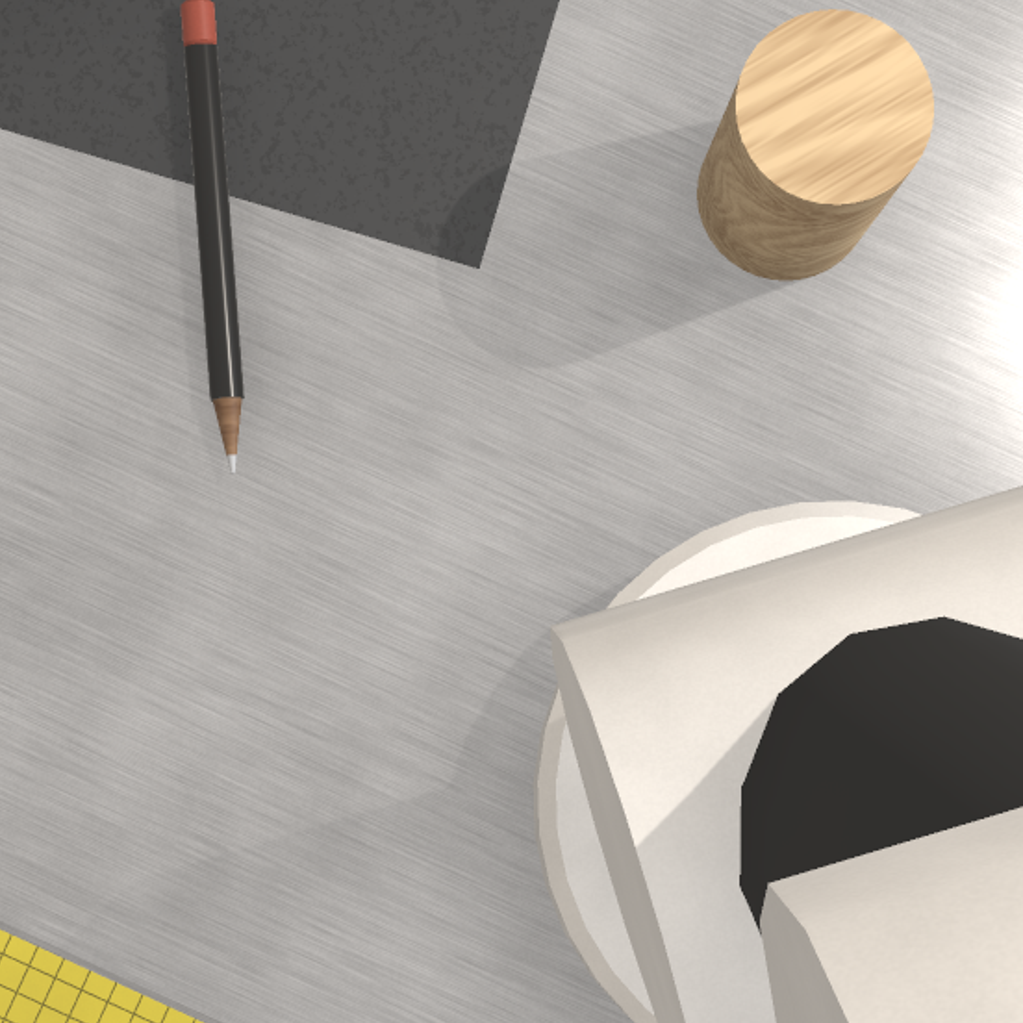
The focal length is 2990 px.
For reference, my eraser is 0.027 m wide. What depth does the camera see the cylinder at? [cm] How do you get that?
Real span ≈ 4.0 cm
Edges: (727, 109), (899, 183)
Span in pixels = sqrt((899 - 727)^2 + (183 - 109)^2) = 187 px
Depth = focal length * real span / span in pixels = 2990 * 4.0 / 187 = 64.0 cm
